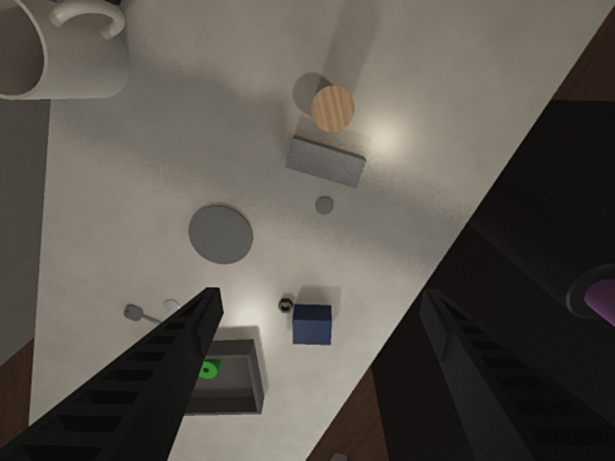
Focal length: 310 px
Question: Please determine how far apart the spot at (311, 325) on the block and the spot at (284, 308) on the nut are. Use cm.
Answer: 5.1 centimetres

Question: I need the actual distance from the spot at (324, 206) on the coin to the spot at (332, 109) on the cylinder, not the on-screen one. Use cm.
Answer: 14 centimetres

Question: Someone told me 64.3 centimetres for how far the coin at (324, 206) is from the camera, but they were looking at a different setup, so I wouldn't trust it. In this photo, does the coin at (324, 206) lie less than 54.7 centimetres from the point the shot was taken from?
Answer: Yes

